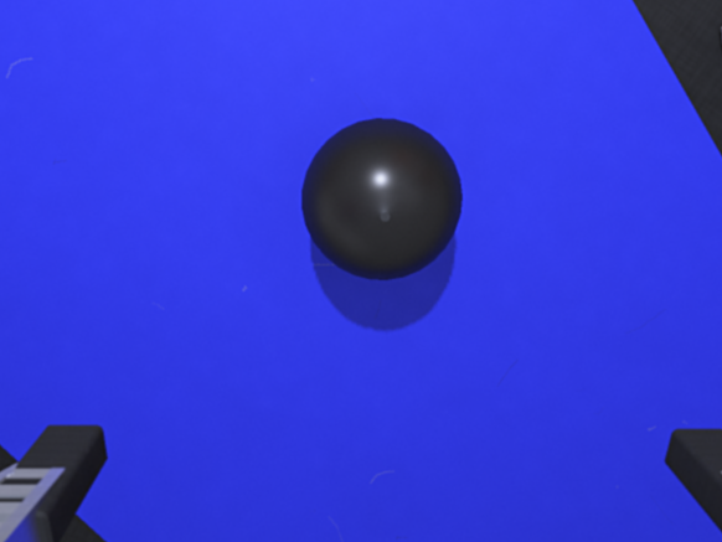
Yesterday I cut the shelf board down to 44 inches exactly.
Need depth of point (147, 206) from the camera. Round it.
Its depth is about 10 inches.
